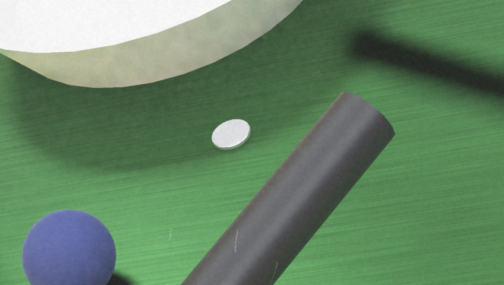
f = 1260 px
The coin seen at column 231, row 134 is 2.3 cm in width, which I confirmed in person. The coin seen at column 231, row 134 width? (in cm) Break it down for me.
True size ≈ 2.3 cm, as given
There's nothing to calculate: the width is 2.3 cm.
